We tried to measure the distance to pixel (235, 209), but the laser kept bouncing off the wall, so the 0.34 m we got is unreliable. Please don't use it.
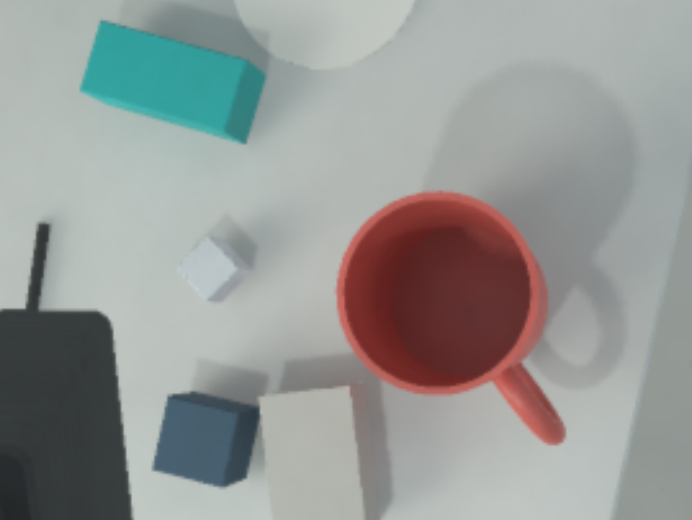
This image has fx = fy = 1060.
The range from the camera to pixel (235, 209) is 0.525 m.
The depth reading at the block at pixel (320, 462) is 0.473 m.
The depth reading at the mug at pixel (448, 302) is 0.494 m.
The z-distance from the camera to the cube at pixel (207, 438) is 0.483 m.
